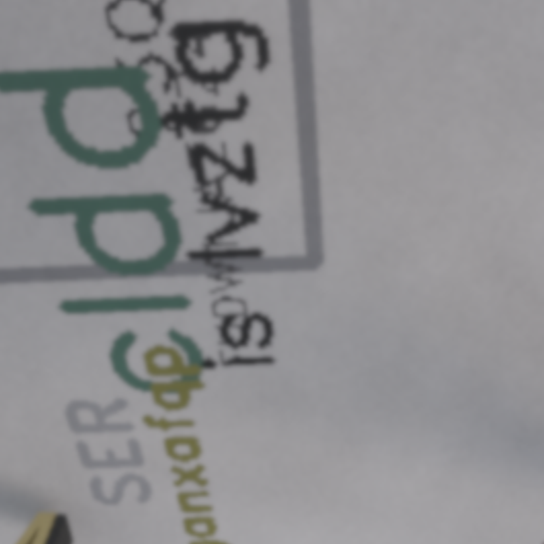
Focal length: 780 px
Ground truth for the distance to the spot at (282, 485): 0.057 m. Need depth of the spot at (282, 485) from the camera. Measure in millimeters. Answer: 57 mm
